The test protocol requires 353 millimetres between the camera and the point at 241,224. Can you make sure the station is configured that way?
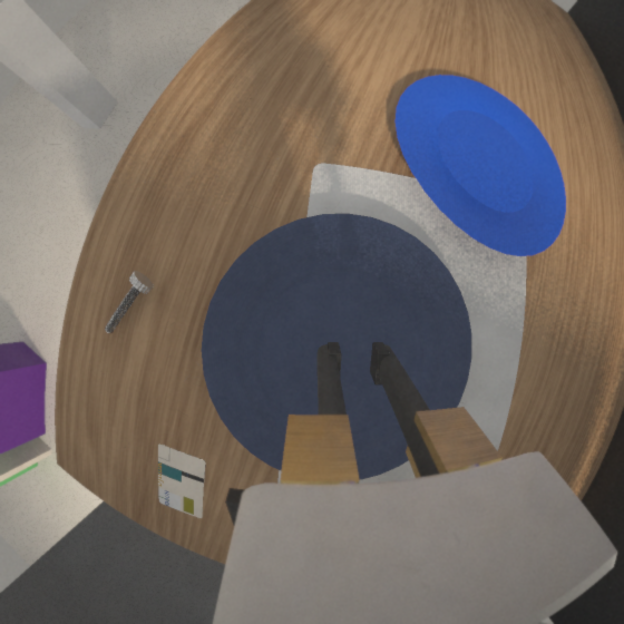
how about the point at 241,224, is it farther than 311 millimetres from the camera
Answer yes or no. No.
